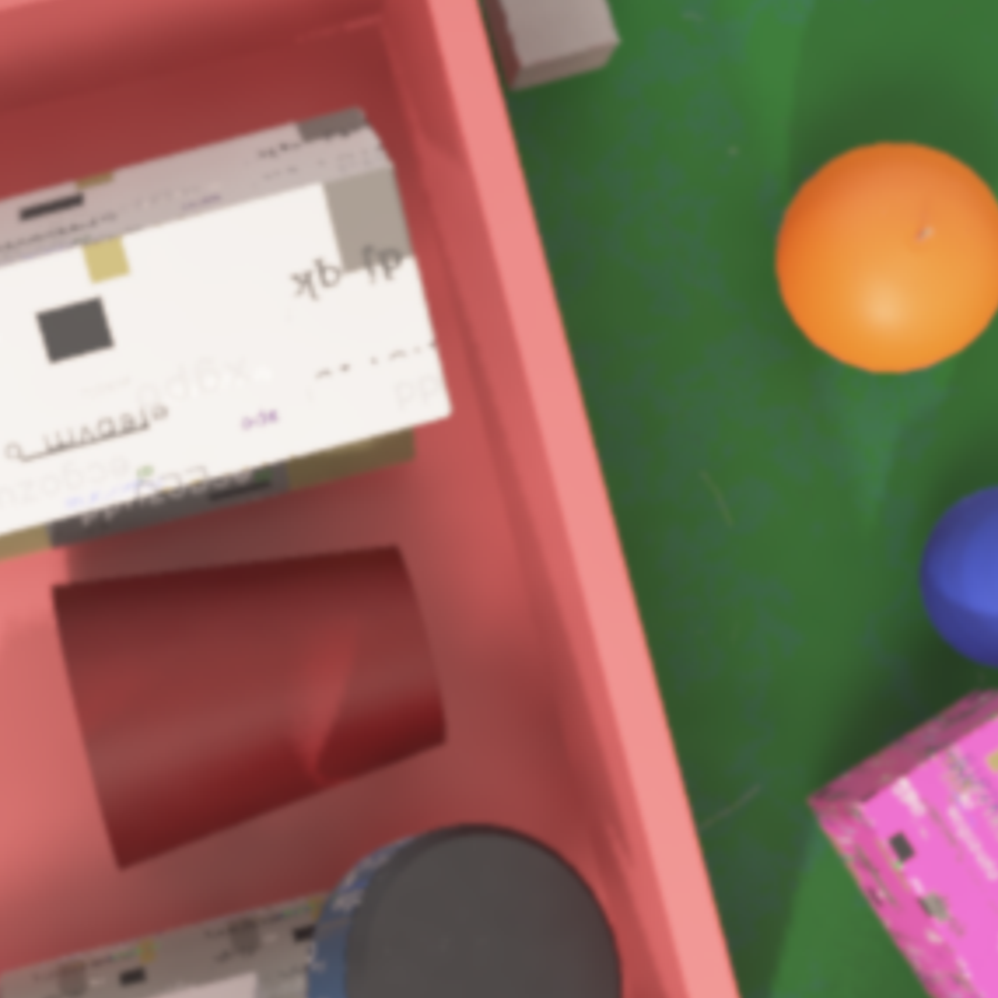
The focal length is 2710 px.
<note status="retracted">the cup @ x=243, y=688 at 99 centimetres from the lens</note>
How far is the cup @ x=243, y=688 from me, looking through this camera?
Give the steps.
Real size: about 7.2 cm
Edge pixels: (223, 564), (283, 802)
Apparent size = sqrt((283 - 223)^2 + (802 - 564)^2) = 245 px
Distance = focal length * real size / apparent size = 2710 * 7.2 / 245 = 79.6 cm
